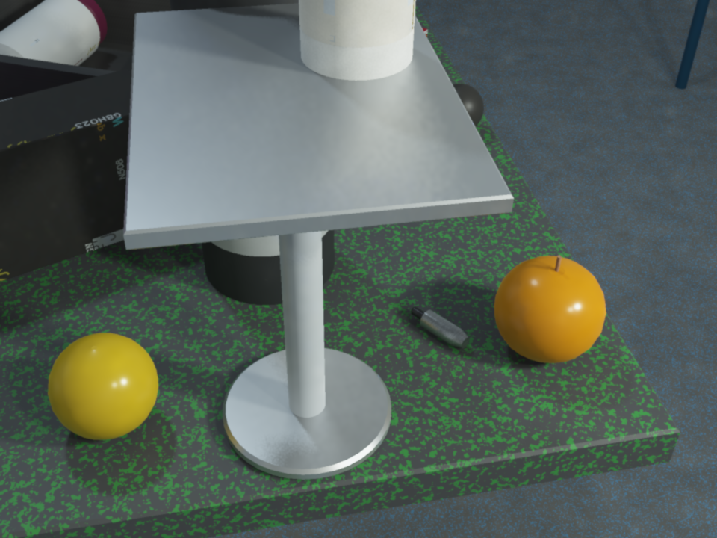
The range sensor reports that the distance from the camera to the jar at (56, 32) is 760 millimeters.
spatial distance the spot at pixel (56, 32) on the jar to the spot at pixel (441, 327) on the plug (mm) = 449
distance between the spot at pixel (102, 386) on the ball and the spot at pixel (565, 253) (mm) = 328
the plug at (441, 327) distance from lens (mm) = 541
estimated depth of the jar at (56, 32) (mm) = 760
